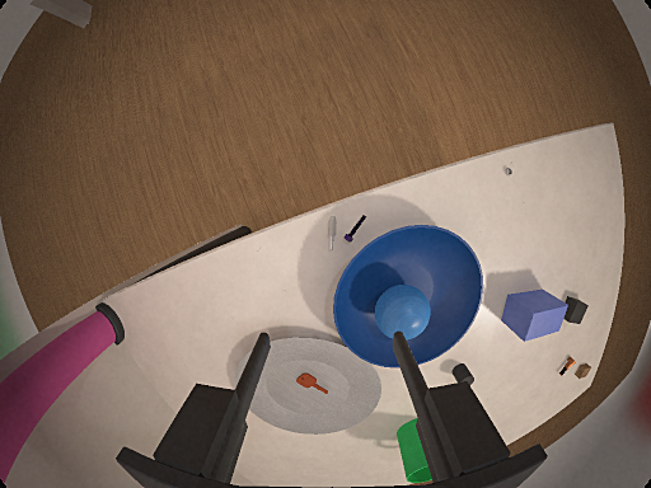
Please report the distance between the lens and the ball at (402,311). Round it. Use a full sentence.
The depth of the ball at (402,311) is 10 inches.
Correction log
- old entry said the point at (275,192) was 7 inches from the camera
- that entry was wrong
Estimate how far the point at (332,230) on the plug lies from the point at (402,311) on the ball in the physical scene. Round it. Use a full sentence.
Taking depth into account, the point at (402,311) on the ball and the point at (332,230) on the plug are 5 inches apart.
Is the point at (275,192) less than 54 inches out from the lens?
yep
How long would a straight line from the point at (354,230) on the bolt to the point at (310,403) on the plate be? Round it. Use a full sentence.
Measured in 3D, the distance from the point at (354,230) on the bolt to the point at (310,403) on the plate is 12 inches.
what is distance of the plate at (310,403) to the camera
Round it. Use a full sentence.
The distance between the lens and the plate at (310,403) is 14 inches.
